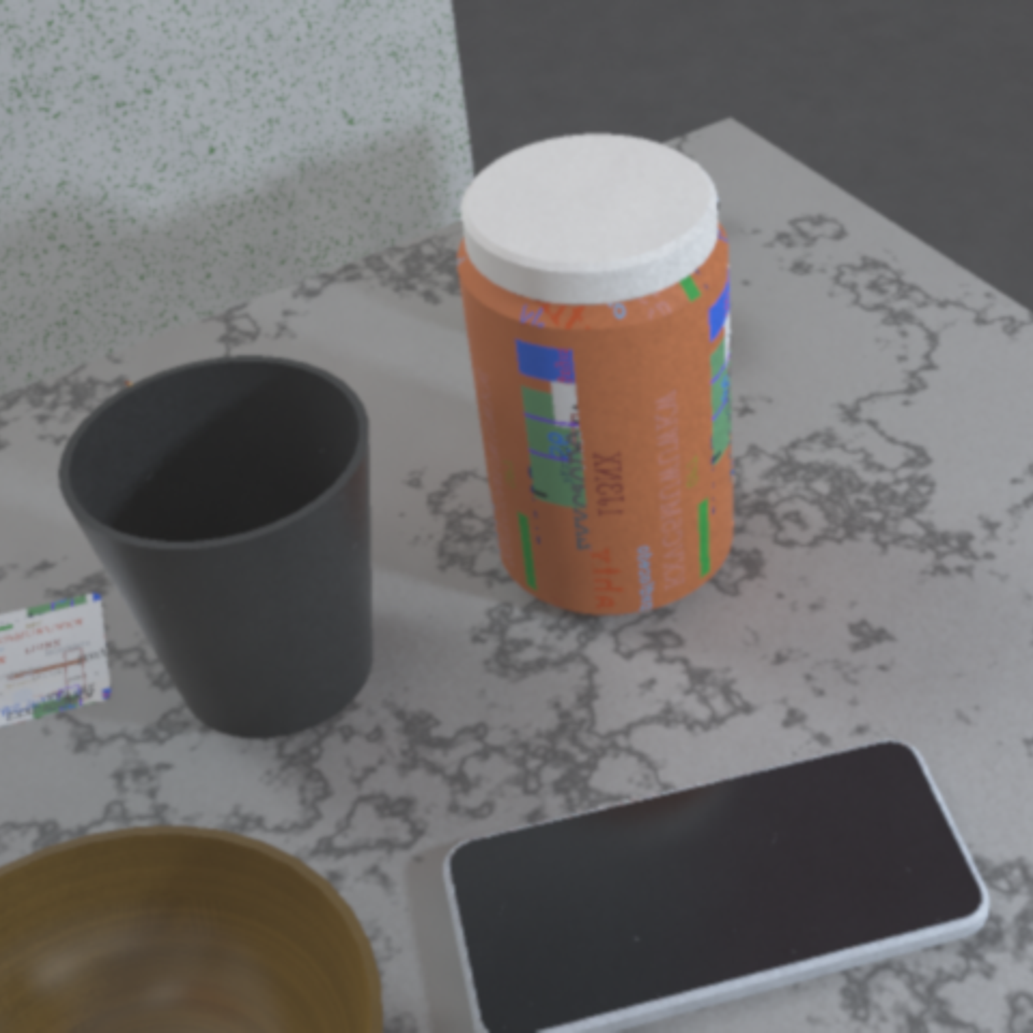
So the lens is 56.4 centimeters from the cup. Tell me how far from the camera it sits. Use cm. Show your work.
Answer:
Distance from the camera ≈ 56.4 cm (as stated)
So the depth is 56.4 cm.
